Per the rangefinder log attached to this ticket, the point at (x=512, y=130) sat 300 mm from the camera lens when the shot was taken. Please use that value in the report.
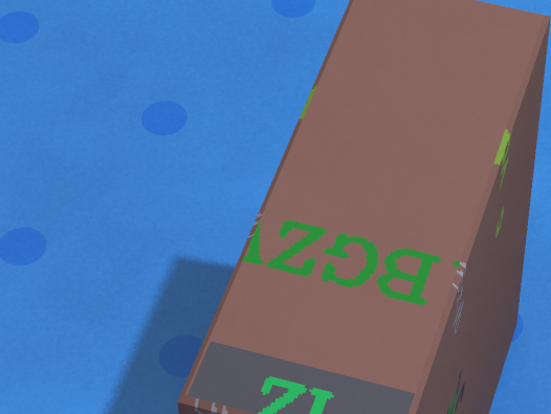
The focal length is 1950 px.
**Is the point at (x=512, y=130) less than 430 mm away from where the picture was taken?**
Yes.

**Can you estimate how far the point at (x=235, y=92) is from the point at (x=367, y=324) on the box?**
As the crow flies, the point at (x=367, y=324) on the box to the point at (x=235, y=92) is 154 mm.

